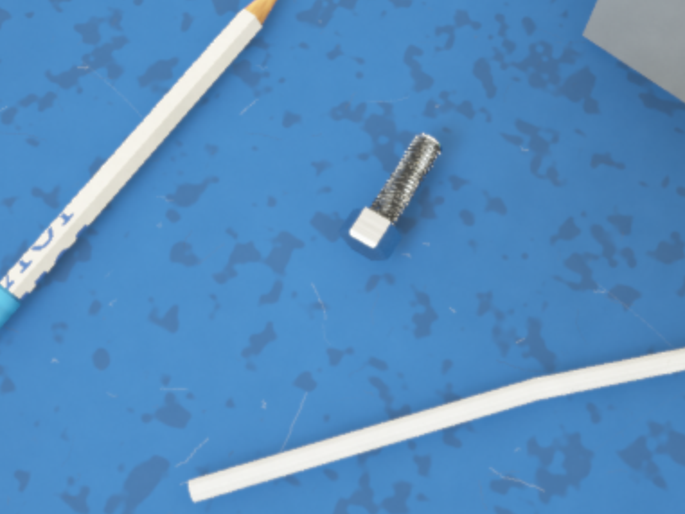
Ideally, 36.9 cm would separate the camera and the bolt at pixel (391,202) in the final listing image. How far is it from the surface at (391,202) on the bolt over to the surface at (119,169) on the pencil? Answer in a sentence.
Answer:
I'd say 7 cm.
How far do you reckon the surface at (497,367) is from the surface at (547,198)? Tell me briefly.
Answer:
4.7 cm or so.
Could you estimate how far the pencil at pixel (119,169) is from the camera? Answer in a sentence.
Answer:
I'd estimate 23.3 cm.
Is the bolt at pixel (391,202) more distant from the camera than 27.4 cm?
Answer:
nope
